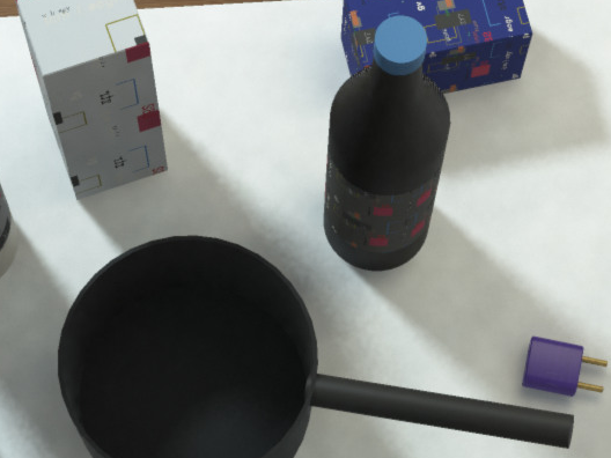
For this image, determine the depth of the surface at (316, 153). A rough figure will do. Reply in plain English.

About 1.4 m from the camera.

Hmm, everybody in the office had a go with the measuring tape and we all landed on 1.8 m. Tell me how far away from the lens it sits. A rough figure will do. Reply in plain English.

According to the information above, 1.8 m.

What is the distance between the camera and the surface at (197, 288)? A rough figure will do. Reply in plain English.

1.7 m from the camera.

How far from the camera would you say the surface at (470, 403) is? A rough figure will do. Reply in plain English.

That's 1.6 m.

